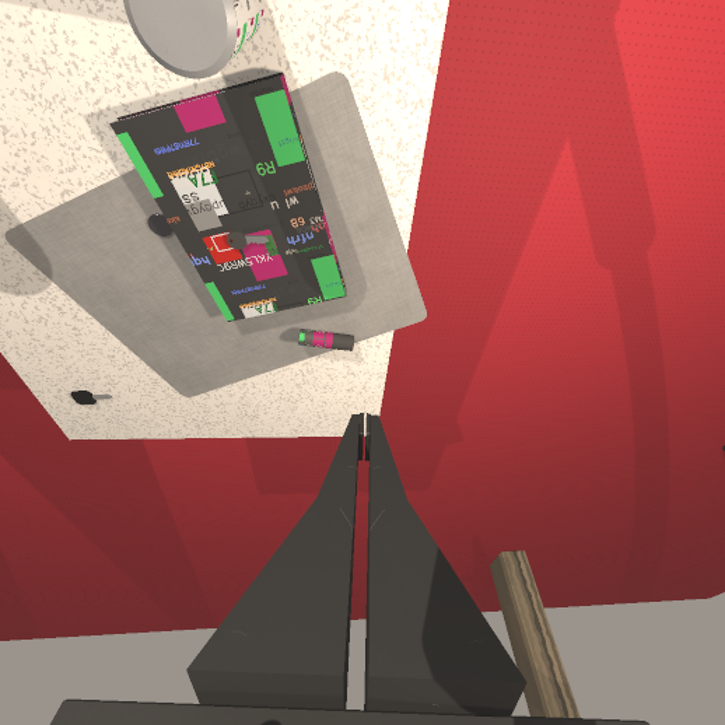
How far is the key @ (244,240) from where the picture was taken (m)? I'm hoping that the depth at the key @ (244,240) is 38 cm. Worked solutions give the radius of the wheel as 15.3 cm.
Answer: 0.401 meters
